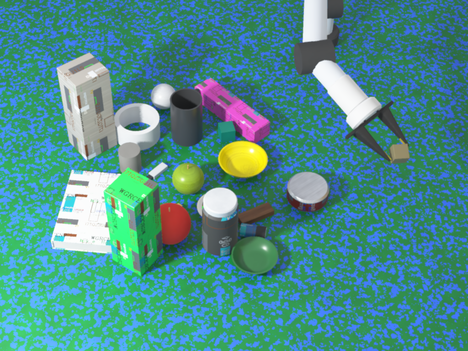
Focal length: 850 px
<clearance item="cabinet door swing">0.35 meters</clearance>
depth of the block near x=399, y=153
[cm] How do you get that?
Actual size ~ 3.6 cm
Edges: (390, 154), (408, 152)
Size in pixels = sqrt((408 - 390)**2 + (154 - 152)**2) = 18 px
Distance = focal length * actual size / size in pixels = 850 * 3.6 / 18 = 170.0 cm
